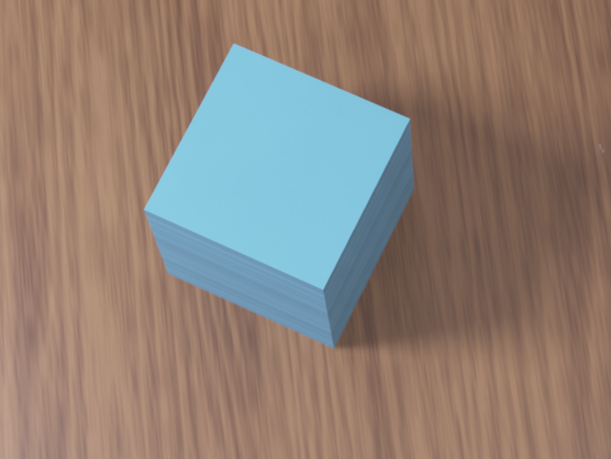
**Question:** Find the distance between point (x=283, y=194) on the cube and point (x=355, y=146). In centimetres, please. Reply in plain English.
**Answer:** It comes to 2.2 centimetres.

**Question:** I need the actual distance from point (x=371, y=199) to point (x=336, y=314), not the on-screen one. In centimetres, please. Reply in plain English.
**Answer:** Somewhere around 3.7 centimetres.

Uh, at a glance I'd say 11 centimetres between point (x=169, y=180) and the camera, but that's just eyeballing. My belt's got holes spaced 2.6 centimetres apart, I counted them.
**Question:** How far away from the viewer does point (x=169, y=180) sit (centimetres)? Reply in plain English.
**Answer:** Roughly 58.8 centimetres.

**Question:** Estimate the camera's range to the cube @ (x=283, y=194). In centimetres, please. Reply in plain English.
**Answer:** It's 58.5 centimetres away.

